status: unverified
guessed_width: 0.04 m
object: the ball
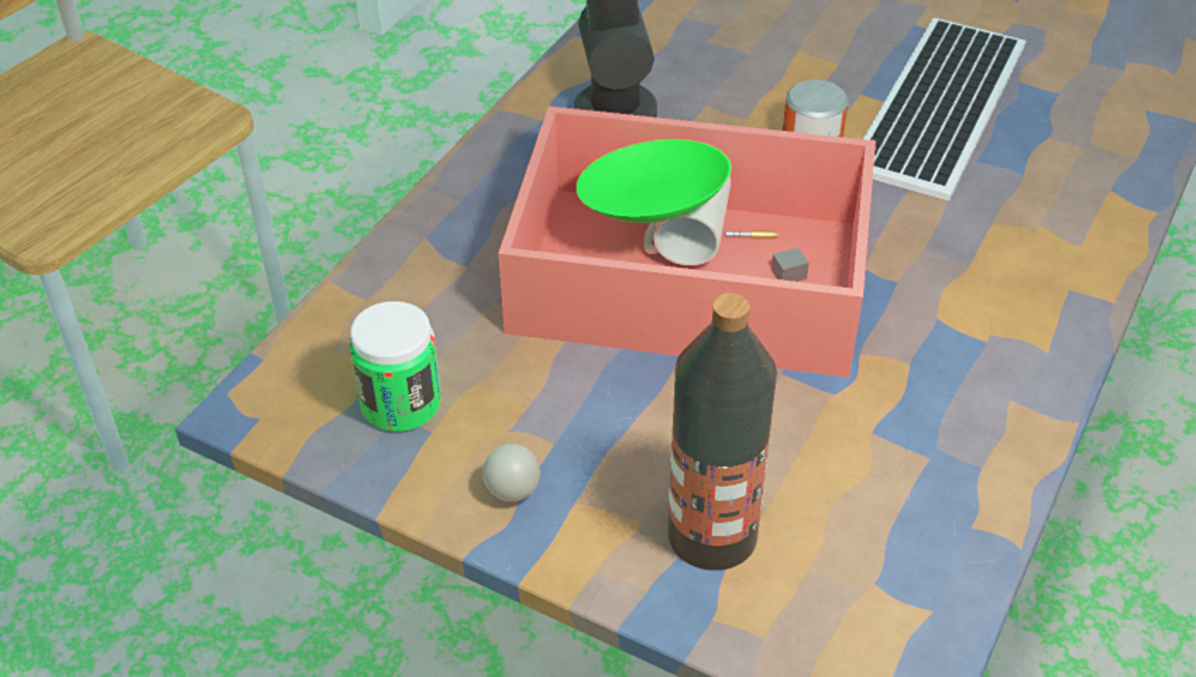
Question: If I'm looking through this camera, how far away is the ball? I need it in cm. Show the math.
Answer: Actual size ≈ 5.5 cm
Edges: (491, 492), (531, 453)
Apparent size = √((531 − 491)² + (492 − 453)²) = 56 px
Focal length ≈ 1480 px
Distance from the camera = focal length × actual size ÷ apparent size = 1480 × 5.5 ÷ 56 = 145.4 cm
